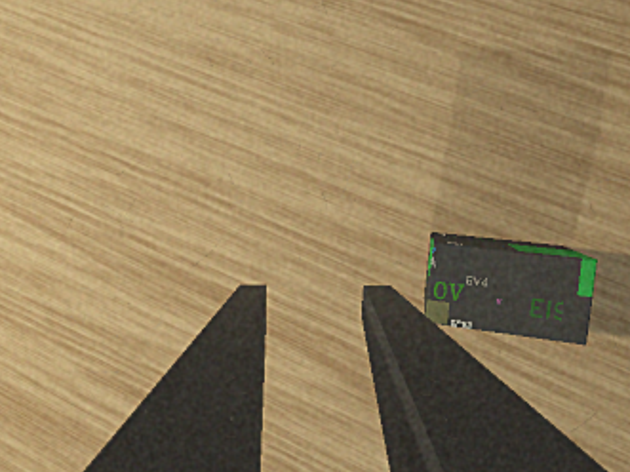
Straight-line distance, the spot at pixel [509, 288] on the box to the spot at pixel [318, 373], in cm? 12.6
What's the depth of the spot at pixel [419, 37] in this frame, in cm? 28.5
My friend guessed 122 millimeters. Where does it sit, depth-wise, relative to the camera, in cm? 28.5
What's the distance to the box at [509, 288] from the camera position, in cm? 23.1
